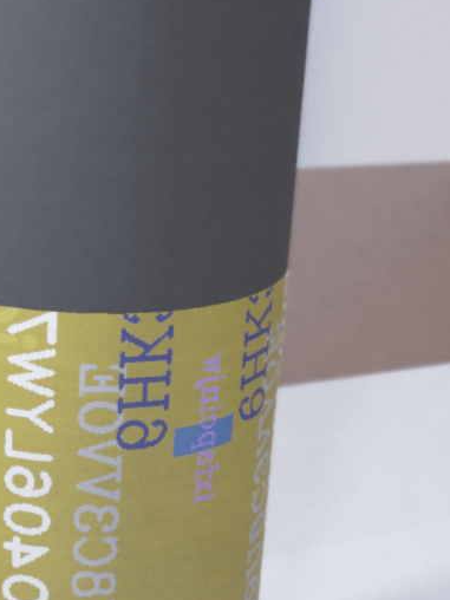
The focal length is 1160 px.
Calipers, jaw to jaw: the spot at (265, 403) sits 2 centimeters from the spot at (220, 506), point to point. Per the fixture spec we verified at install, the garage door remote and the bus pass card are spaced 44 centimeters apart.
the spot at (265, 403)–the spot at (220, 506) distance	2 centimeters.
